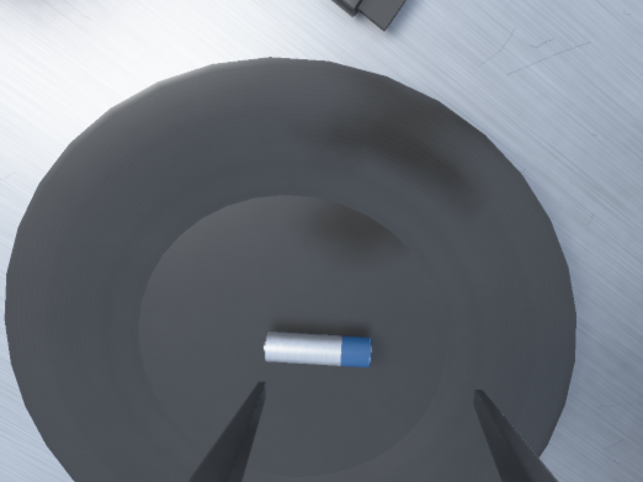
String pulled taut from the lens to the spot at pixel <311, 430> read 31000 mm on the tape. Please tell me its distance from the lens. Roughly 240 mm. The 31000 mm figure must have the wrong number or unit.
